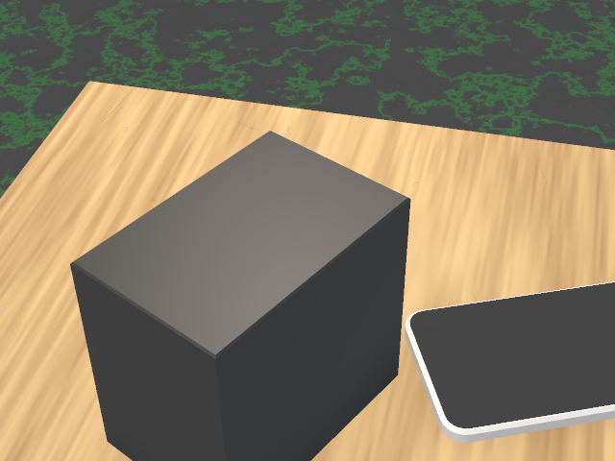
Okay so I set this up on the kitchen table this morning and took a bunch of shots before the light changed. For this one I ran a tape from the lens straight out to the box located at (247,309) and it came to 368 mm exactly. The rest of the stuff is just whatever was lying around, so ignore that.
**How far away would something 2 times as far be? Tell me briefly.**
That would be 736 mm.

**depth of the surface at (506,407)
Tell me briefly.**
It's 459 mm away.

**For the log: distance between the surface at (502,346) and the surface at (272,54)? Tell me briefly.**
1740 mm

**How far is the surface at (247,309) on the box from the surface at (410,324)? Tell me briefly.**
150 mm

